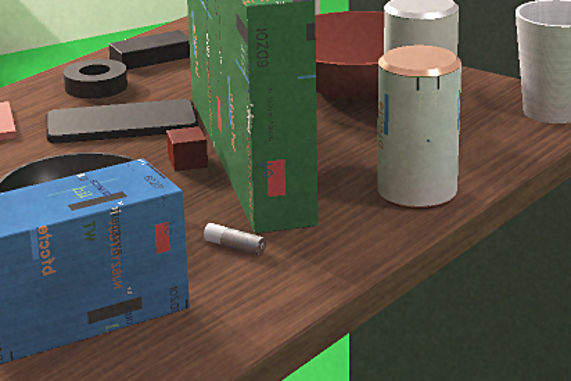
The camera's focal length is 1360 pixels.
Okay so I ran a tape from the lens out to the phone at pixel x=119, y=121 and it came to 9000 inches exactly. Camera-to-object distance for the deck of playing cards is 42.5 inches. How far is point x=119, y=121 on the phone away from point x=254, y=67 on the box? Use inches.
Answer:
Around 11.5 inches.
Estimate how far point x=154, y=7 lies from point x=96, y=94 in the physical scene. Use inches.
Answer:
Around 99.7 inches.
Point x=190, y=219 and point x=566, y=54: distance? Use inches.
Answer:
Around 15.1 inches.
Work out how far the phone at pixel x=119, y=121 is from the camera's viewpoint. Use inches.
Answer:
That 9000 inches doesn't fit this picture. I'd estimate 50.6 inches.
